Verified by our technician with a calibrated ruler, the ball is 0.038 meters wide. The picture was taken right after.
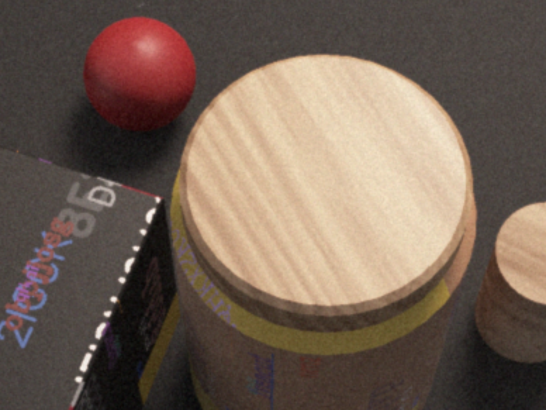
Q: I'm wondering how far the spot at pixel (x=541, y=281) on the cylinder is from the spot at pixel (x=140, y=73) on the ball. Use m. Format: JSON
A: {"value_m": 0.151}
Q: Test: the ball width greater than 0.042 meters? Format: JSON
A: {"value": false}
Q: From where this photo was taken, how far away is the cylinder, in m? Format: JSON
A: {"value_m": 0.443}
